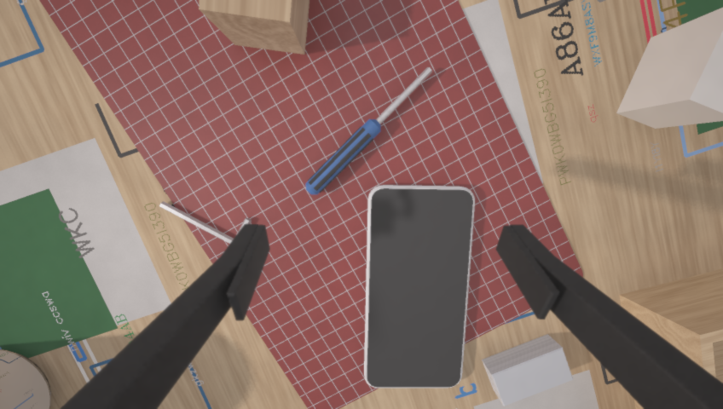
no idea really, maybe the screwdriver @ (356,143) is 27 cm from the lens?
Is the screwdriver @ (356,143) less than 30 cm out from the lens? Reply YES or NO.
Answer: YES
